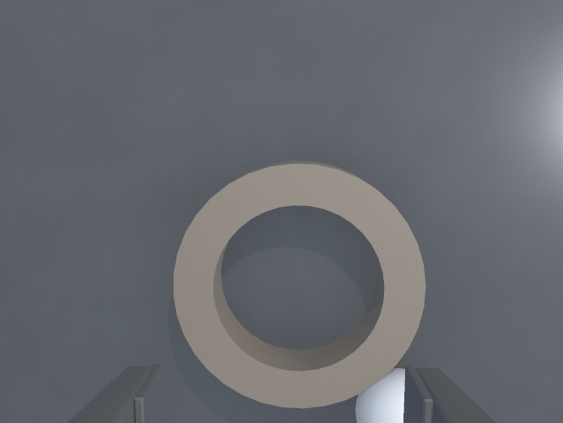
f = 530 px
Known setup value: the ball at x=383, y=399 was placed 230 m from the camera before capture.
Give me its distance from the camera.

230 m can't be right. It looks like about 234 mm.

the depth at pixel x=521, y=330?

It's roughly 261 mm from the lens.

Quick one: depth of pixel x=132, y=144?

The depth is 254 mm.

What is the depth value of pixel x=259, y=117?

Its depth is about 250 mm.

